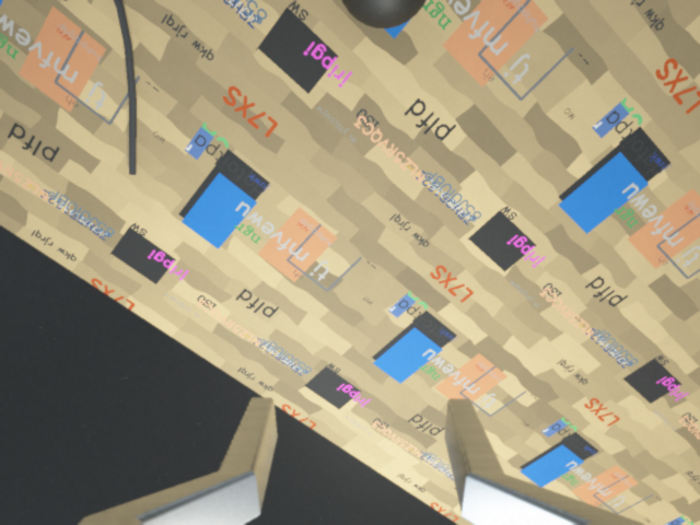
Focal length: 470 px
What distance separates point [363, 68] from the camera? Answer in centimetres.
Roughly 36.6 cm.
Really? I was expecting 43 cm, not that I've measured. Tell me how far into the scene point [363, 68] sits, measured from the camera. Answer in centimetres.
Roughly 36.6 cm.
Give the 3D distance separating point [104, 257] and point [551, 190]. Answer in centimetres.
Roughly 41.6 cm.
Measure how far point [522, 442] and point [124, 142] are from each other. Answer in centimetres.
Roughly 51.7 cm.
